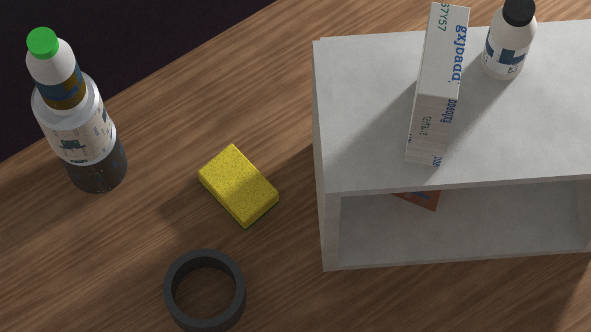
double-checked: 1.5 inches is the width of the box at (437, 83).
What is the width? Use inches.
1.5
